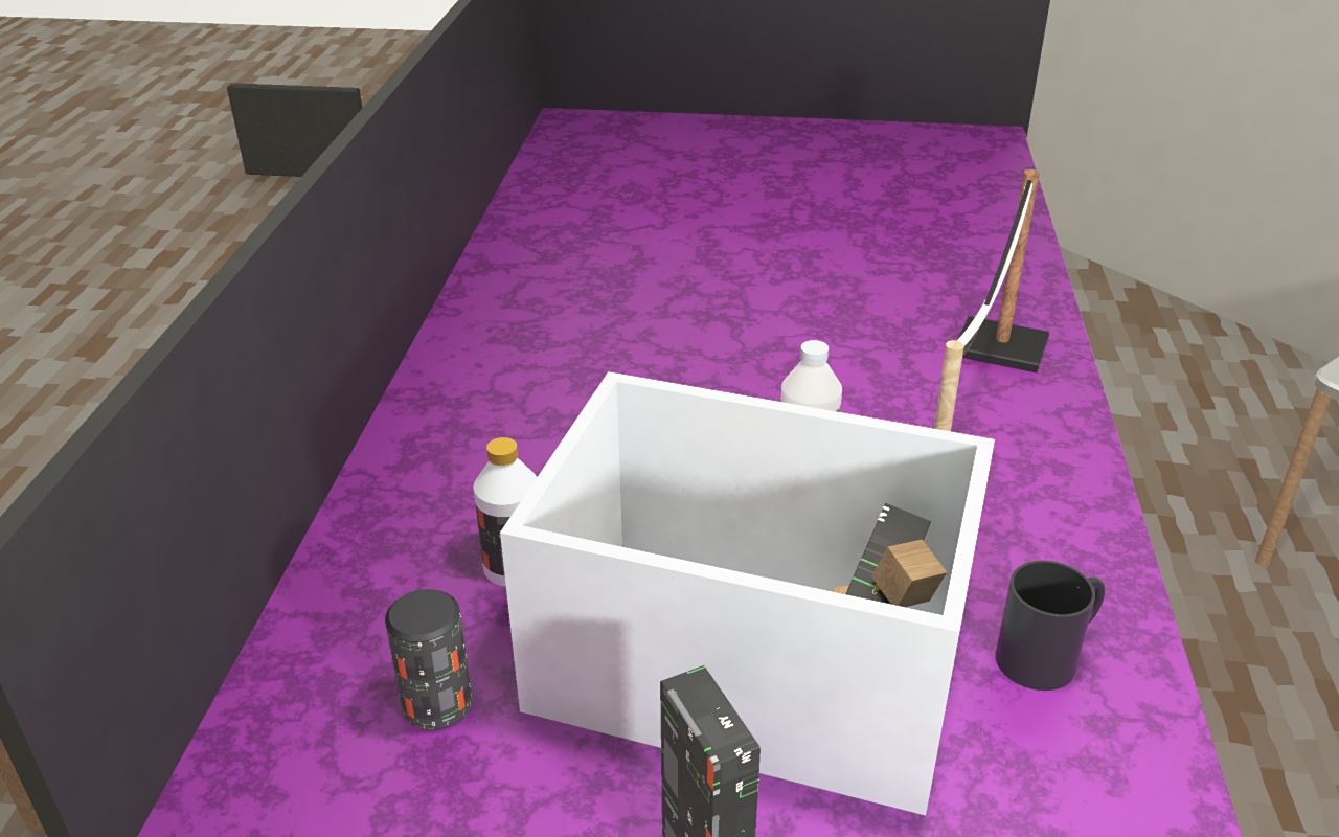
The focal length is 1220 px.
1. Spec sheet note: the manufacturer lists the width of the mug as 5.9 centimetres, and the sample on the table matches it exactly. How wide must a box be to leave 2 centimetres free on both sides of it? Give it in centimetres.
9.9 centimetres.
